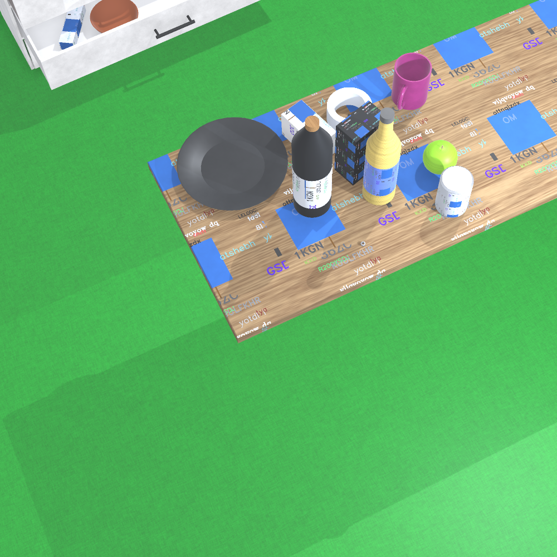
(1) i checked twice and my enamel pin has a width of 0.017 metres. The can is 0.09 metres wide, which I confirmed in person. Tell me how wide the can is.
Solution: 0.09 metres
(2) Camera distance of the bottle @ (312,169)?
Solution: 2.65 metres
